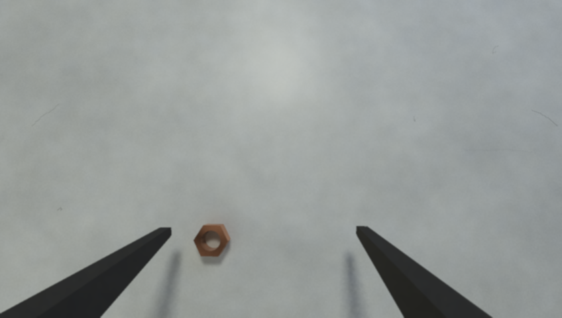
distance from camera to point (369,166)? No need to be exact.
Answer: 14 cm
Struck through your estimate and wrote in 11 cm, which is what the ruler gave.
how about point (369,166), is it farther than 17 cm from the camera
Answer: no
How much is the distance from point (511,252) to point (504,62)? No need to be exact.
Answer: 9 cm
